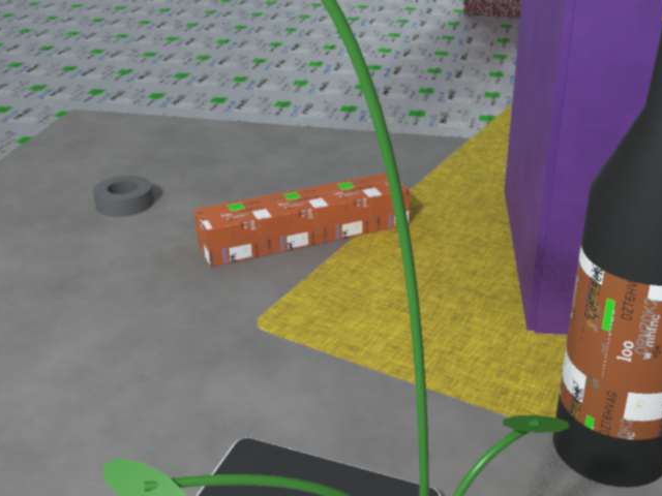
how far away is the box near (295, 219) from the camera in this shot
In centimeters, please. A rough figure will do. 78 cm
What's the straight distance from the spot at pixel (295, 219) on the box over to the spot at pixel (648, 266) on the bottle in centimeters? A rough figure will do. 39 cm
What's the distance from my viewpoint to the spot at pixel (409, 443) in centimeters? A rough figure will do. 57 cm
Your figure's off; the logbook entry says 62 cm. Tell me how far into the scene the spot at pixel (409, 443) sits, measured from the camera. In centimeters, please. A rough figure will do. 62 cm
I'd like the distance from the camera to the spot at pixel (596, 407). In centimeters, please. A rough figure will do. 56 cm
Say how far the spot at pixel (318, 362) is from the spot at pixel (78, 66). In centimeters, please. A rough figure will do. 338 cm
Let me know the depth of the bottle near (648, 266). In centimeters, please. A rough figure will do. 49 cm
